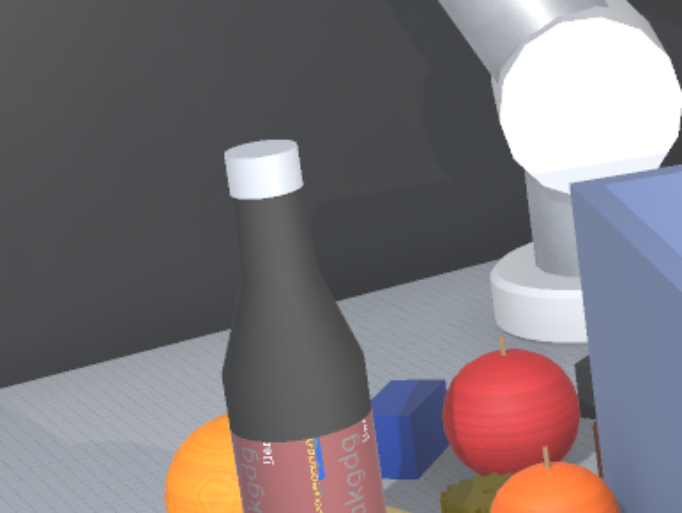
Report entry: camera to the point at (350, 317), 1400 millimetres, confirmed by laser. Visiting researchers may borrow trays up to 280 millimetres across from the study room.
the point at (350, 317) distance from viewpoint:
1400 millimetres
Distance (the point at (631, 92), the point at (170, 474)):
353 millimetres
